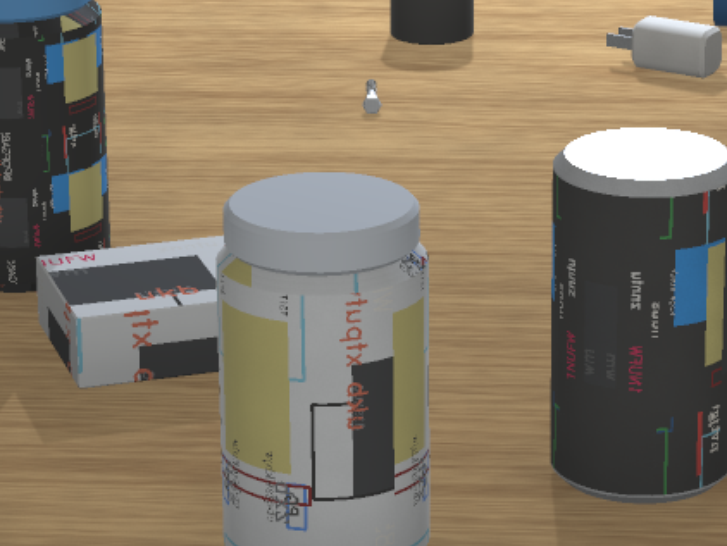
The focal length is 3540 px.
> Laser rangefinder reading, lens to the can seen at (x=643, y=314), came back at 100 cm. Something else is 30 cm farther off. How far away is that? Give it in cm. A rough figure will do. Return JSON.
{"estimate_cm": 130}
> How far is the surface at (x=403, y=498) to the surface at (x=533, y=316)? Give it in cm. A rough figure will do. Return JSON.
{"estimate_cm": 21}
